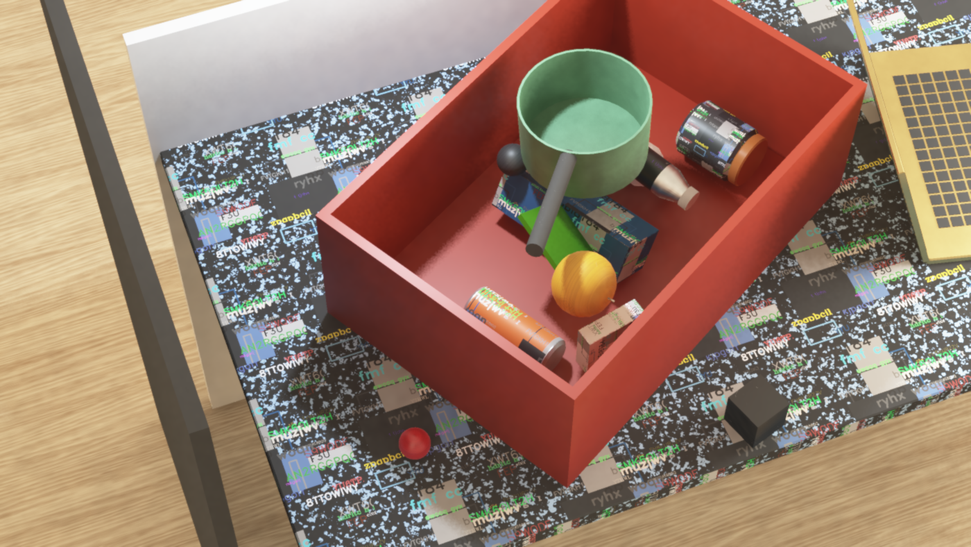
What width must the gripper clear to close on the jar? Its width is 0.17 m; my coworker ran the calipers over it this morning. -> The jar measures 0.17 m across.
